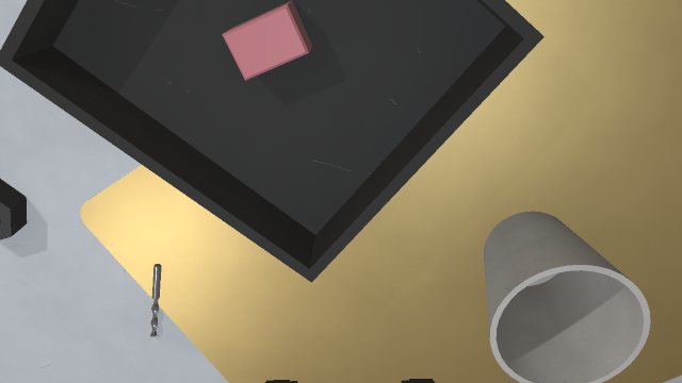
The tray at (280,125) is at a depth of 0.31 m.
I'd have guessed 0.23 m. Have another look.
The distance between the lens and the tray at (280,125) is 0.31 m.
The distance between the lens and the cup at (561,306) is 0.322 m.
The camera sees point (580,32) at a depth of 0.286 m.
